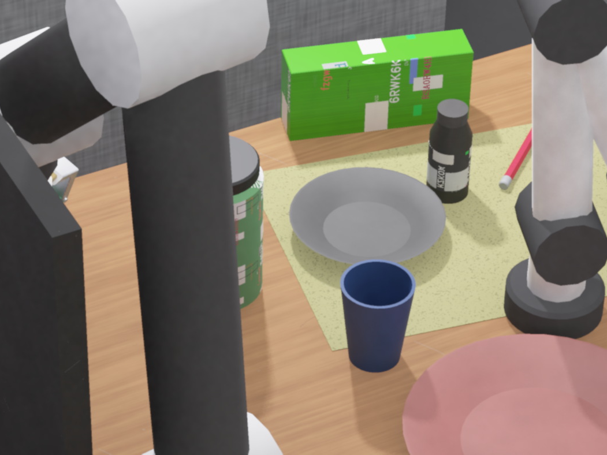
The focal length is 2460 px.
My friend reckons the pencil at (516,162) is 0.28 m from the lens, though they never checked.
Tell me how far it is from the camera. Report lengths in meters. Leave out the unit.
2.46
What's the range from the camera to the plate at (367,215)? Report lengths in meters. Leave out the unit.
2.4
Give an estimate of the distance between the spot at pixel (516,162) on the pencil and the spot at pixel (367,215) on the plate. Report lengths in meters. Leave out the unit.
0.17
